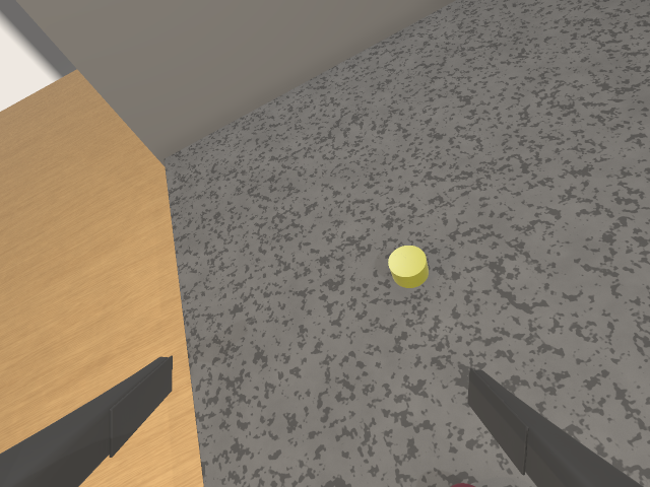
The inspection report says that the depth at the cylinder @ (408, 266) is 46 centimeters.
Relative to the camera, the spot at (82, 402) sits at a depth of 132.3 centimeters.
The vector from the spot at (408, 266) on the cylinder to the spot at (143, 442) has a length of 113 centimeters.
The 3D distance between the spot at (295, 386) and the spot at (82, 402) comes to 126.4 centimeters.
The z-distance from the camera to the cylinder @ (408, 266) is 46 centimeters.
